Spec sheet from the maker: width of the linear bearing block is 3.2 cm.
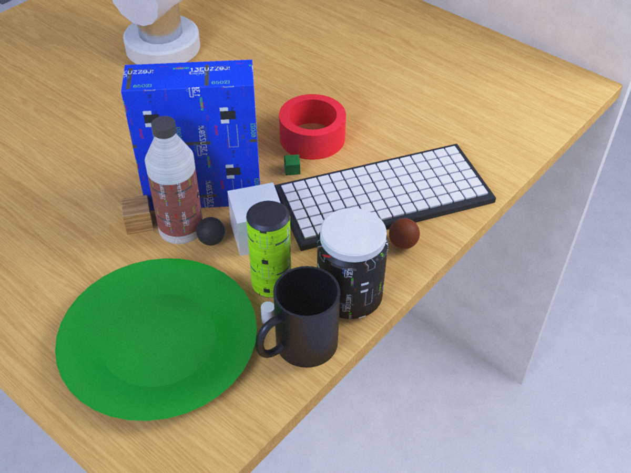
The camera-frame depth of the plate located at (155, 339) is 97.8 cm.
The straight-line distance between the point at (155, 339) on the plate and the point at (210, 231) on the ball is 17.1 cm.
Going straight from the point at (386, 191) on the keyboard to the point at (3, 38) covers 80.2 cm.
